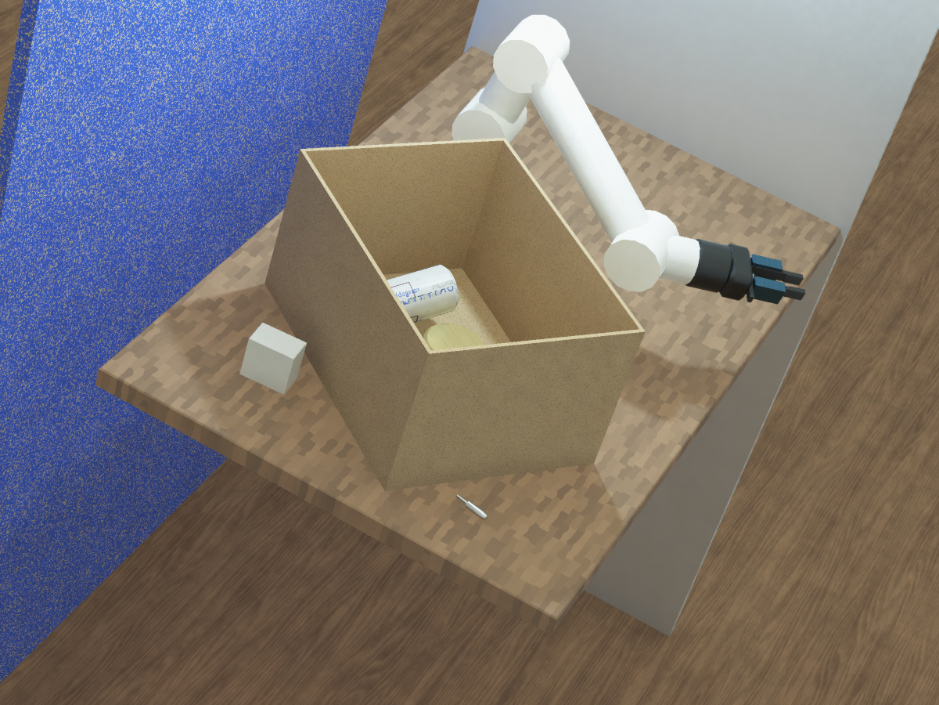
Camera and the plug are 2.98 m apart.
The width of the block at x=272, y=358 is 0.07 m.
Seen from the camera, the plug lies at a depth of 2.98 m.
